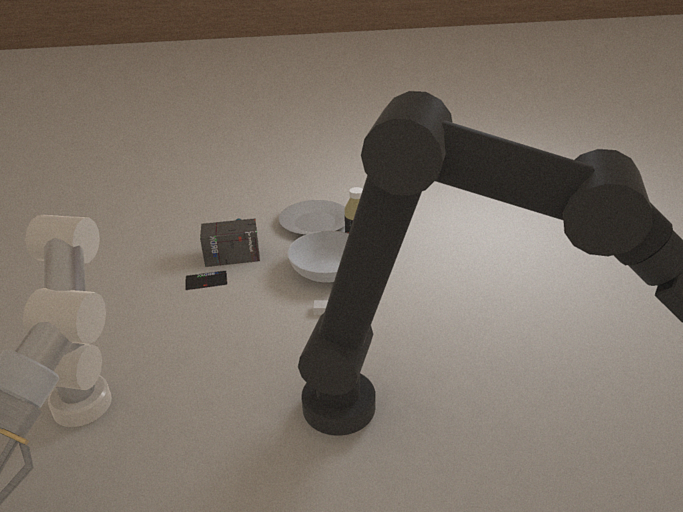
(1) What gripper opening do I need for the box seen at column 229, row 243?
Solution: 0.12 m
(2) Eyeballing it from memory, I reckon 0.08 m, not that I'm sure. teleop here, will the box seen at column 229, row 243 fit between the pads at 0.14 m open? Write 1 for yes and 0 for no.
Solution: 1
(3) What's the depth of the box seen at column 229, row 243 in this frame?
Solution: 1.25 m
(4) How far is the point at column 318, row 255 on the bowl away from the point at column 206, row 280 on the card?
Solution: 0.25 m
